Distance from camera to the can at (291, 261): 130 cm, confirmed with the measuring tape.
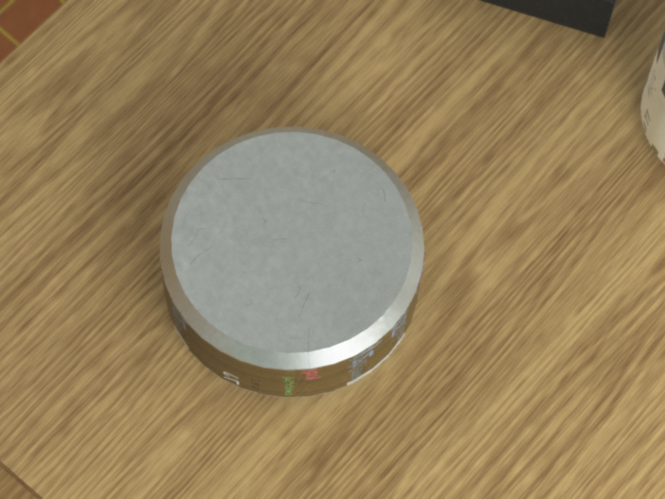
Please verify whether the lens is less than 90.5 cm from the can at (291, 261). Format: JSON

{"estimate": false}

